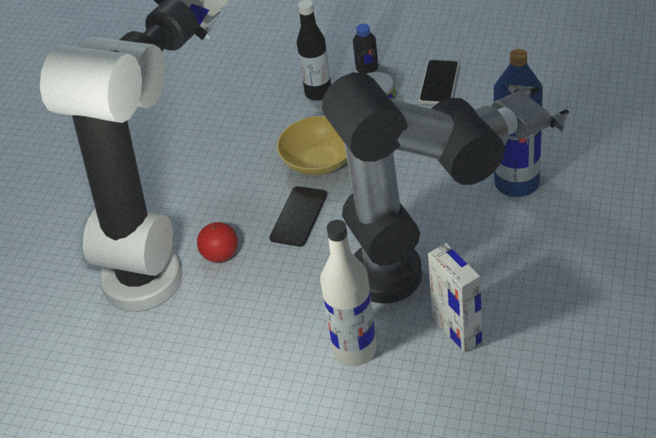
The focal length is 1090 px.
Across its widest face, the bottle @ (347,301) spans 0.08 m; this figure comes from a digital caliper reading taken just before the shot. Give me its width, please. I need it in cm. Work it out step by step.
True span ≈ 8.0 cm (given)
Answer: 8.0 cm
